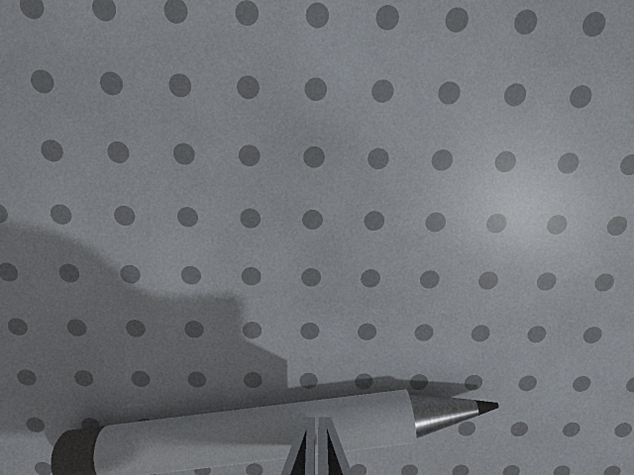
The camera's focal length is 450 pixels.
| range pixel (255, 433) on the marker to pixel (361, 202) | 3 in. |
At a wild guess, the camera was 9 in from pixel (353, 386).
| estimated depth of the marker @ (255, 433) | 5 in. |
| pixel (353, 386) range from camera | 6 in. |
